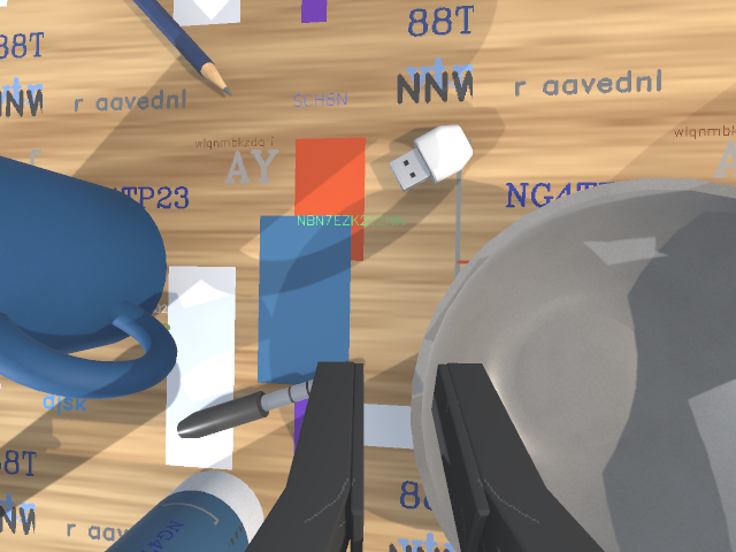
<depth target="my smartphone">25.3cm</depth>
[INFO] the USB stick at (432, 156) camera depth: 13.9cm
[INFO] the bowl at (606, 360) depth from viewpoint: 13.7cm
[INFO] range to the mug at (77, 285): 11.9cm
